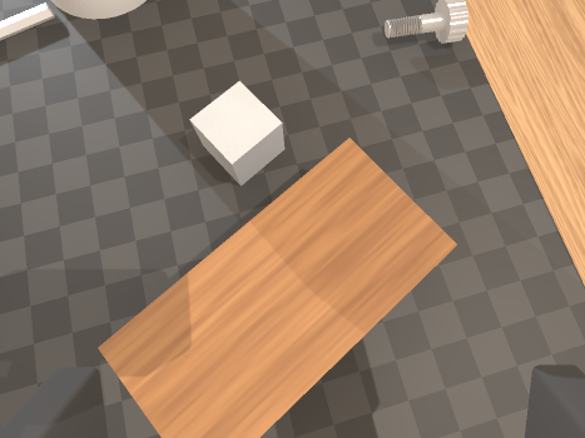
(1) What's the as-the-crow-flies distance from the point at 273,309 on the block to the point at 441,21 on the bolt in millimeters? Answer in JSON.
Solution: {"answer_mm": 145}
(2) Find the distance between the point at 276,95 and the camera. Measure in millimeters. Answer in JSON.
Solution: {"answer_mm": 193}
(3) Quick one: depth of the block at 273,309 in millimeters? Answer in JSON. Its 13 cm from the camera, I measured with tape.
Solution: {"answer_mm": 130}
